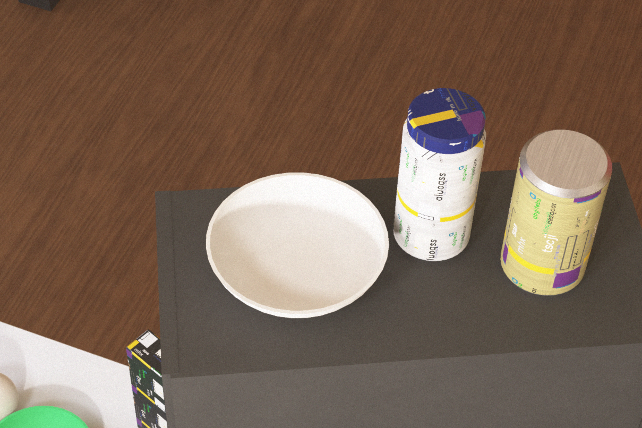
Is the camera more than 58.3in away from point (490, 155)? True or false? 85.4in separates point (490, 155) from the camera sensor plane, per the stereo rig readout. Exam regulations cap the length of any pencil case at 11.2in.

True

